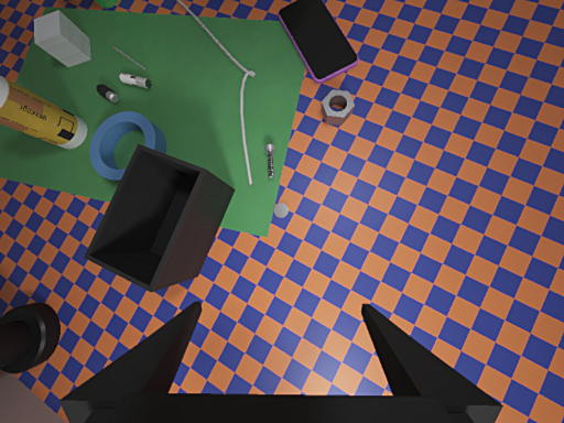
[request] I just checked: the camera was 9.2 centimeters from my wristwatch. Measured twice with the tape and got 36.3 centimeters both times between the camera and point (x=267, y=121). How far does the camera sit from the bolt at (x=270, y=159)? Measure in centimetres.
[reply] 33.9
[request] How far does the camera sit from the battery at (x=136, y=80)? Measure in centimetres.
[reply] 39.1
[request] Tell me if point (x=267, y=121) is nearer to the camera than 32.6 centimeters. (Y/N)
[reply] N
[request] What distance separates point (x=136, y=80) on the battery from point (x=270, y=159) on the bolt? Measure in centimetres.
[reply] 31.1
